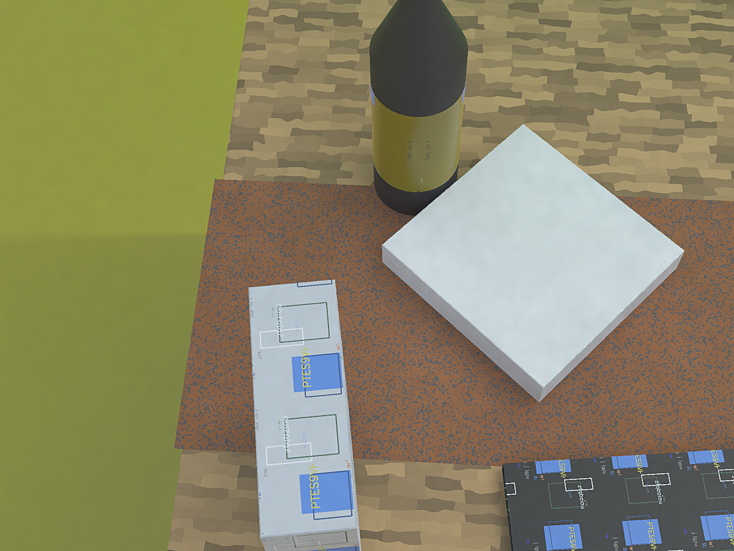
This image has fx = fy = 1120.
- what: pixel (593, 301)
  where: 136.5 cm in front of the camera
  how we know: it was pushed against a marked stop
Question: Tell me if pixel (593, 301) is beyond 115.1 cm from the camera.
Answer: yep

